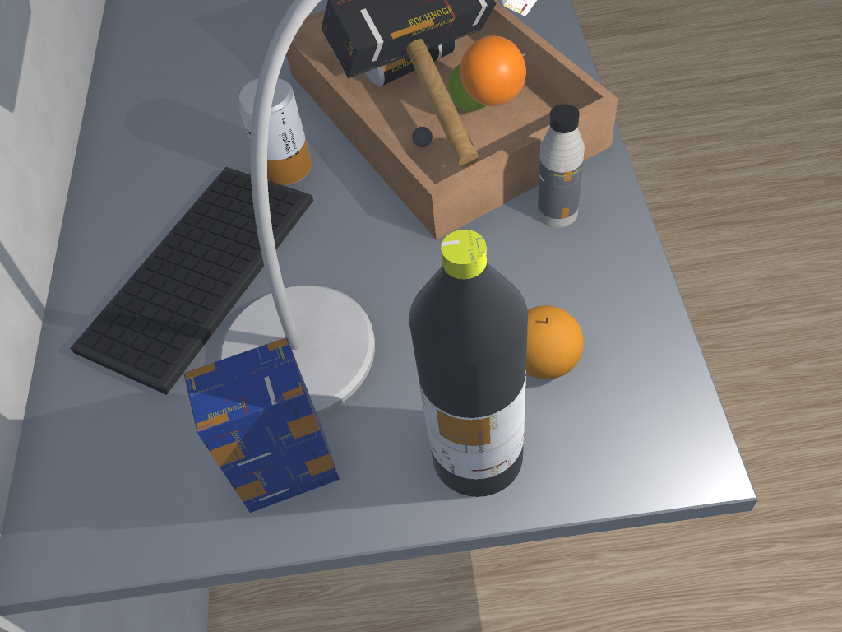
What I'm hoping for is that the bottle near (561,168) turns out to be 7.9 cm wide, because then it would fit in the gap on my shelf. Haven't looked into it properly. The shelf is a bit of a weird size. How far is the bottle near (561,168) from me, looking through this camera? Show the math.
True span ~ 4.6 cm
Edges: (540, 164), (582, 167)
Span in pixels = sqrt((582 - 540)**2 + (167 - 164)**2) = 42 px
Focal length ~ 820 px
Distance from the camera = focal length * true span / span in pixels = 820 * 4.6 / 42 = 89.8 cm
